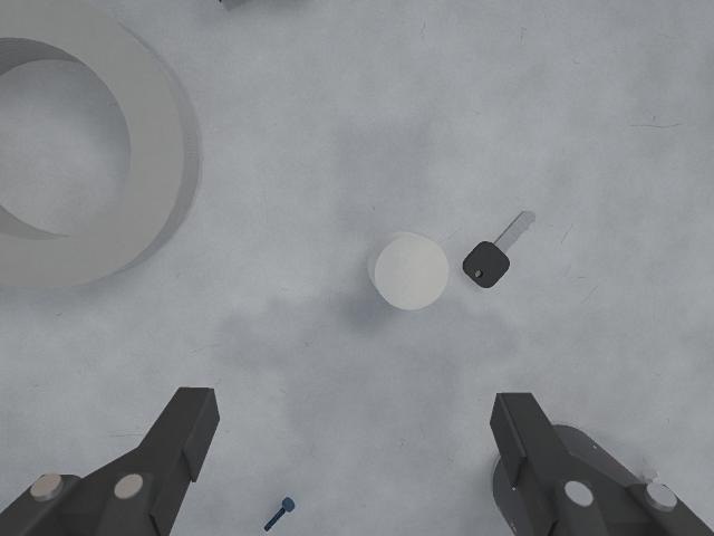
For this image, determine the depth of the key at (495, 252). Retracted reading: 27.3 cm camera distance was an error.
Depth: 20.7 cm.
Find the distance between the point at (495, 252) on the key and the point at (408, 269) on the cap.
Around 5.5 cm, point to point.
